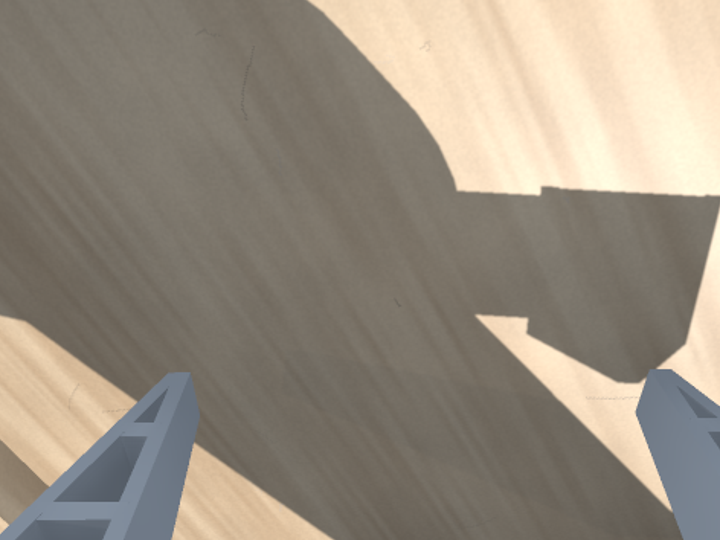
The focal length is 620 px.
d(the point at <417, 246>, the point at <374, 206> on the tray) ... 11 mm.
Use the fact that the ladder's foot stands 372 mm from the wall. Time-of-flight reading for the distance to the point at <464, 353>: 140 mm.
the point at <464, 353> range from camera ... 140 mm.
